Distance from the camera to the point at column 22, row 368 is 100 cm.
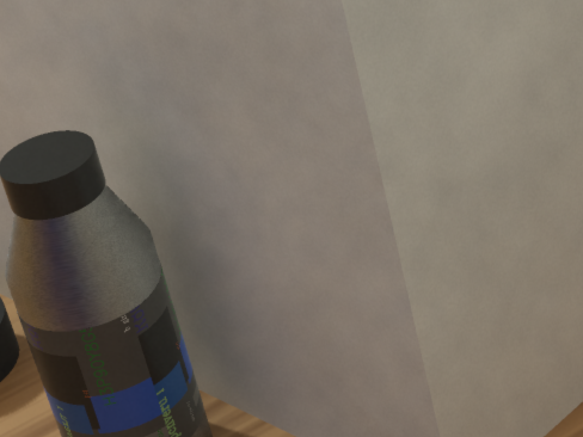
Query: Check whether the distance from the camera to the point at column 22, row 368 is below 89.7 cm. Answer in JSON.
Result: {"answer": false}
